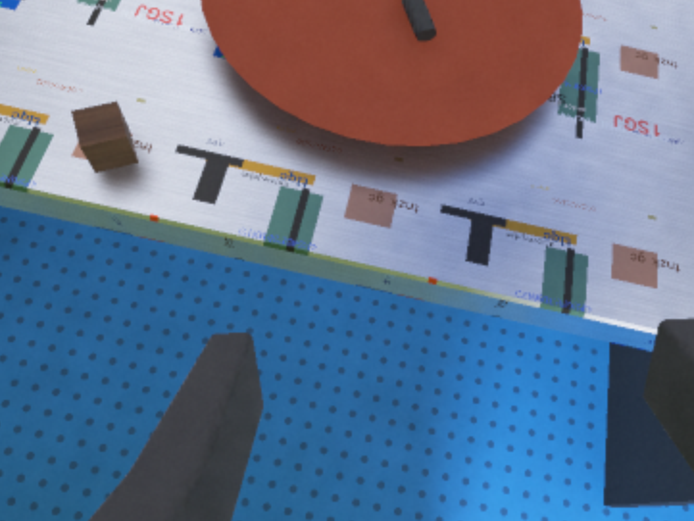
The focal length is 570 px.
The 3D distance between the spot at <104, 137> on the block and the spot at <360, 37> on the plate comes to 6.8 inches.
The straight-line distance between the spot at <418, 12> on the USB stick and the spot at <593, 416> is 33.9 inches.
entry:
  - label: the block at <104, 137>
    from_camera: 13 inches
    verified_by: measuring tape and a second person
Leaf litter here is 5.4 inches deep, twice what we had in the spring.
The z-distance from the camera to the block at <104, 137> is 13 inches.
